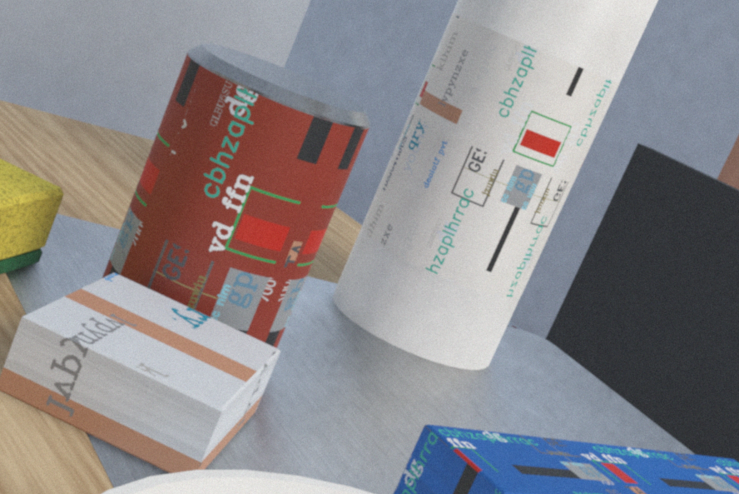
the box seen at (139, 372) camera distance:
14 inches
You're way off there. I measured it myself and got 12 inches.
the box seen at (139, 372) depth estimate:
12 inches
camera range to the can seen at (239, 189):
14 inches
